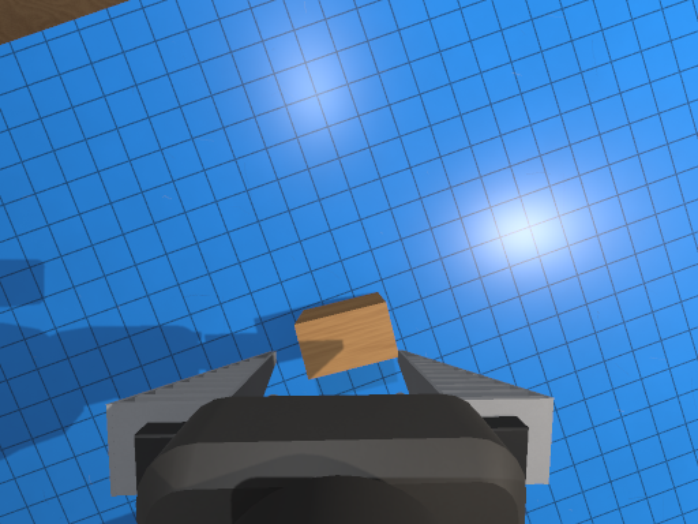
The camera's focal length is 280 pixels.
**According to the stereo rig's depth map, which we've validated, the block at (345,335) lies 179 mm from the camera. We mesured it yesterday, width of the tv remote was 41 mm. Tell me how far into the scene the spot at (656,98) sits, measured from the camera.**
220 mm

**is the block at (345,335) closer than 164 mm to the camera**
Nope

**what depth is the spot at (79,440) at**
220 mm

